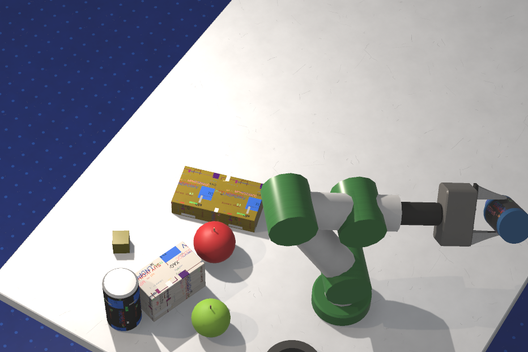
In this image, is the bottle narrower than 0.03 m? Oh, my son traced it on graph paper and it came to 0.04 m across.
No.
